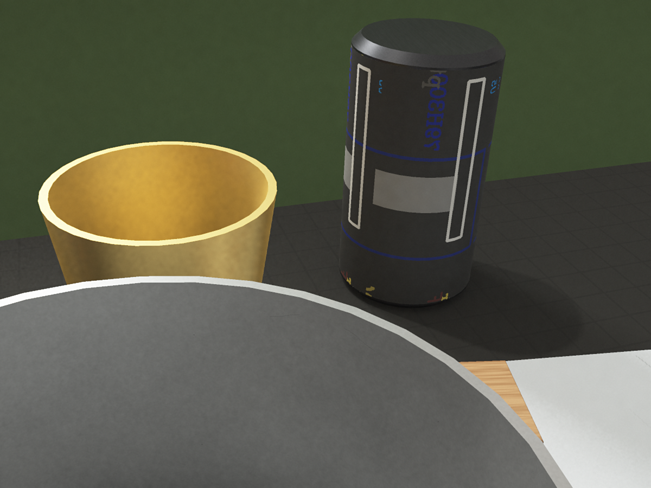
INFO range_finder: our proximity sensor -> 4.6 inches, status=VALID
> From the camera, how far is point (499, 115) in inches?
29.9
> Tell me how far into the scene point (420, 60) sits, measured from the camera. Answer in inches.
11.7
